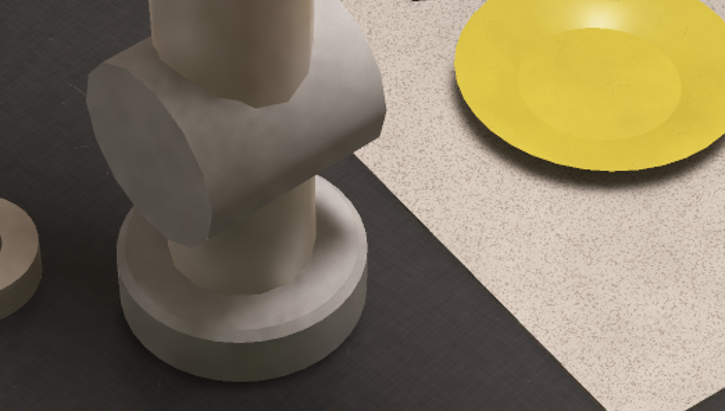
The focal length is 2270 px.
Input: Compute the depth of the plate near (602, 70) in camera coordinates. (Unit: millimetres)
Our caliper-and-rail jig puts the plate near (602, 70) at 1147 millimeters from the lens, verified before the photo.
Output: 1147 millimeters
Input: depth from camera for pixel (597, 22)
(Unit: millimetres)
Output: 1169 millimeters
